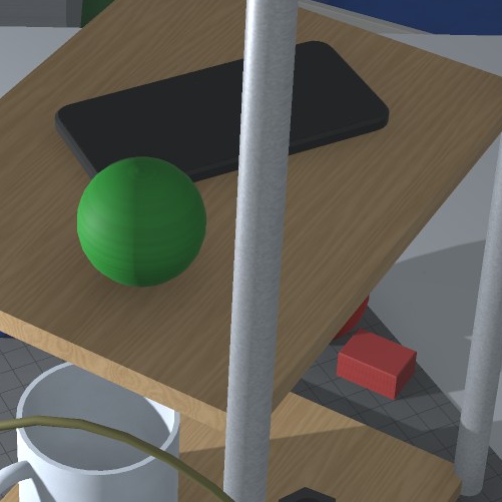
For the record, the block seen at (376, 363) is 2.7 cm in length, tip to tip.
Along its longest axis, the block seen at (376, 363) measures 2.7 cm.
